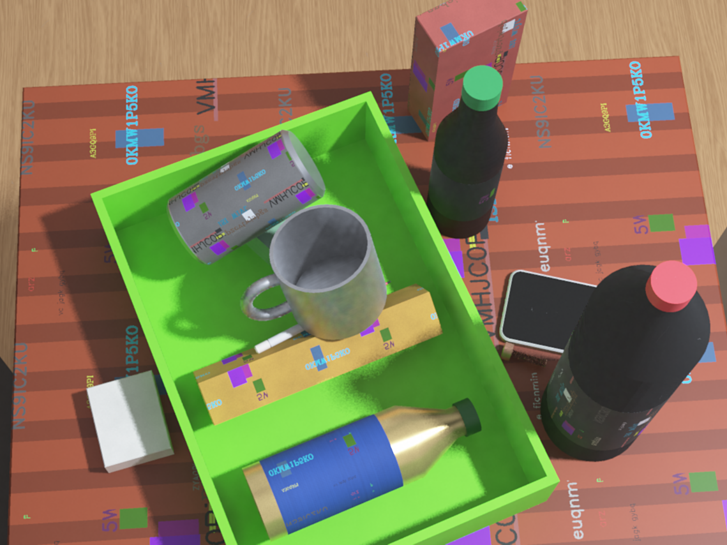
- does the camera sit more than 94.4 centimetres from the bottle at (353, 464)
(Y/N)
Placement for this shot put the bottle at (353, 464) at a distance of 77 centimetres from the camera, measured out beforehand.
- N
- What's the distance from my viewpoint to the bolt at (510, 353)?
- about 83.6 centimetres
